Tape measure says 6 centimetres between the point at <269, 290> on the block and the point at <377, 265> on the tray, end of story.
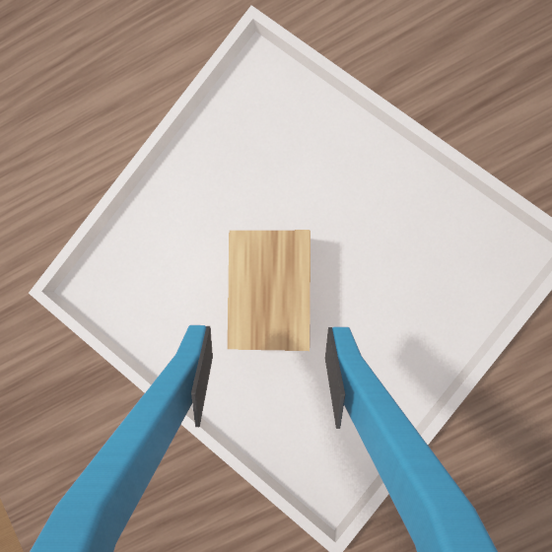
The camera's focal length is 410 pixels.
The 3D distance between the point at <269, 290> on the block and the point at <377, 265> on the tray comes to 6 centimetres.
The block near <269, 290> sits 18 centimetres from the camera.
